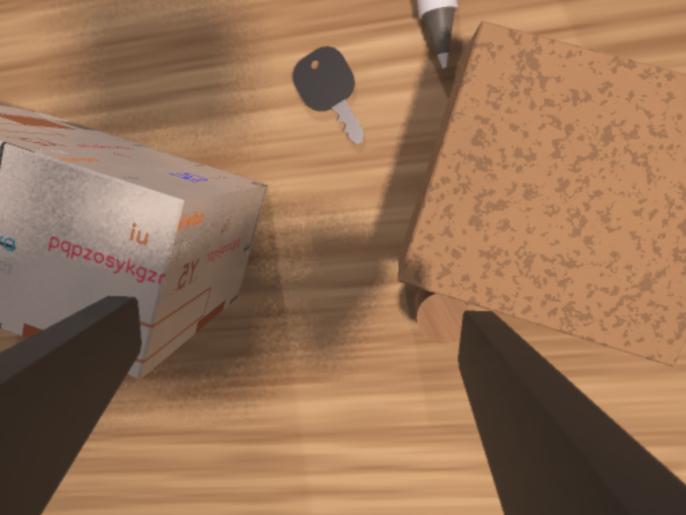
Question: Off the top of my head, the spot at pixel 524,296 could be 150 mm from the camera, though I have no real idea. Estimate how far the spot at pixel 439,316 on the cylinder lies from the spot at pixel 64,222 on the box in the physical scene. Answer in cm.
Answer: approx. 13.6 cm

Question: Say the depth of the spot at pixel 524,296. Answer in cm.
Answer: approx. 17.4 cm

